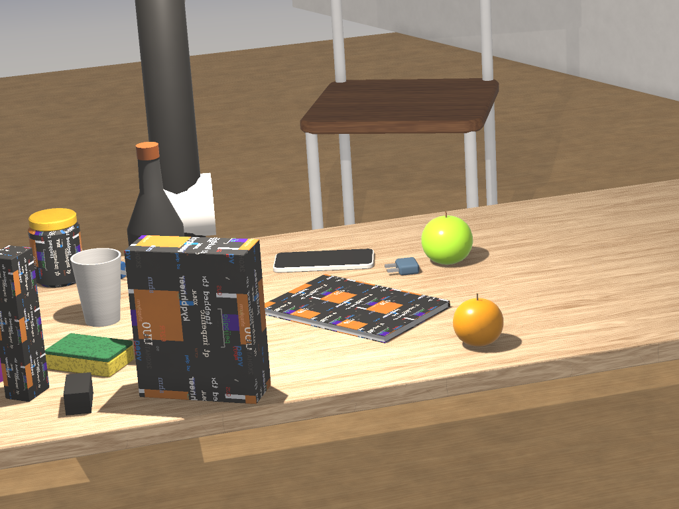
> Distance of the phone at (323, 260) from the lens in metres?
It's 2.75 m away.
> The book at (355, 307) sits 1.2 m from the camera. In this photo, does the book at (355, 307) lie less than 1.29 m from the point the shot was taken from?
Yep.
